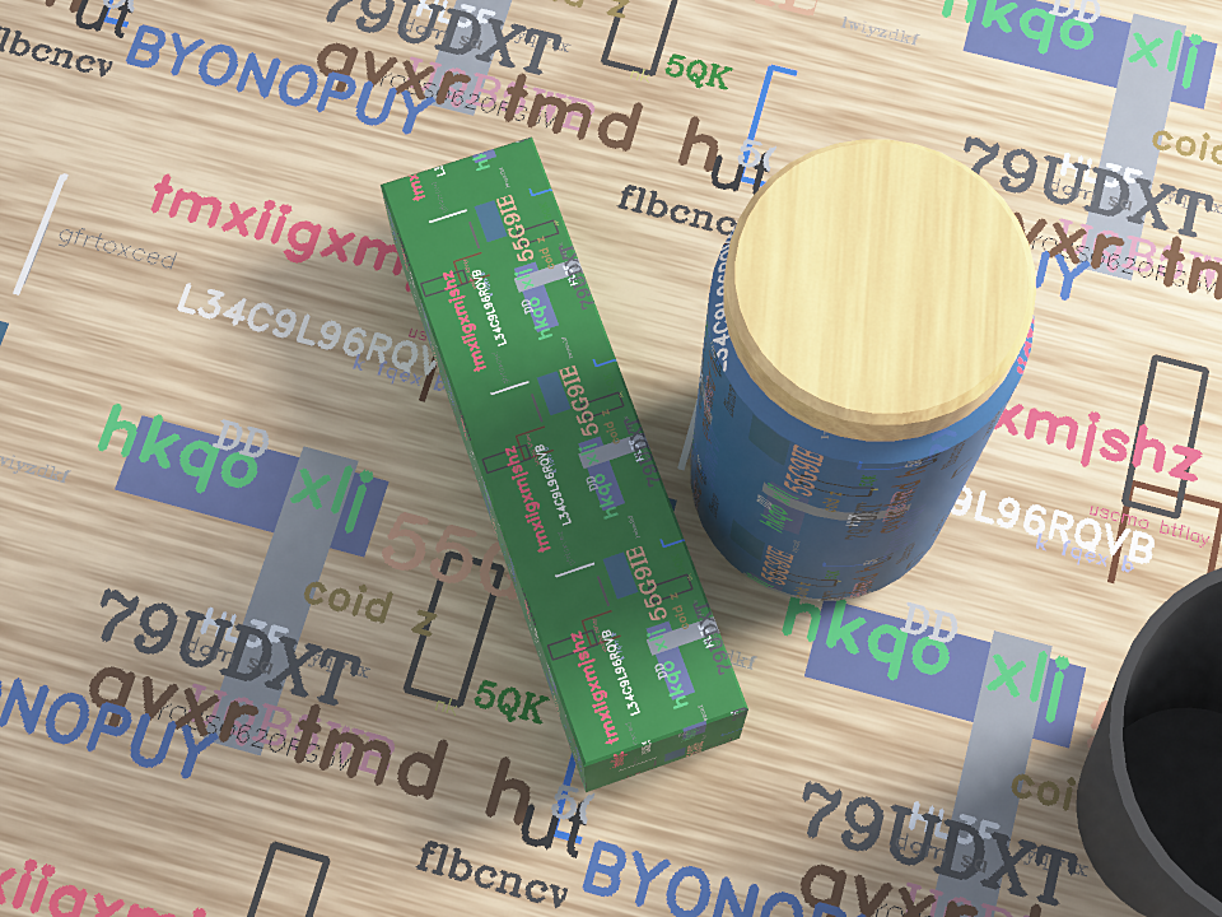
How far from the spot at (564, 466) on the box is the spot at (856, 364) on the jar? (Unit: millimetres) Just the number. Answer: 128
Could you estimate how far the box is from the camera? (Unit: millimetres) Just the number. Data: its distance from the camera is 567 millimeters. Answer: 567
